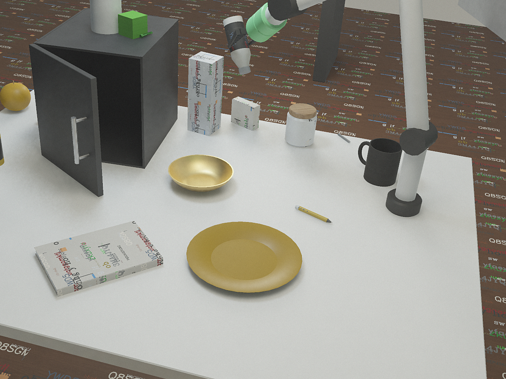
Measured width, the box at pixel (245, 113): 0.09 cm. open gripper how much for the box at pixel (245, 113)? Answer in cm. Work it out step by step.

0.09 cm can't be right, so I'll go by the picture.
Depth ≈ 182.7 cm
Edge pixels: (231, 108), (259, 119)
Apparent size = √((259 − 231)² + (119 − 108)²) = 30 px
Focal length ≈ 640 px
Actual size = depth × apparent size ÷ focal length = 182.7 × 30 ÷ 640 = 8.6 cm
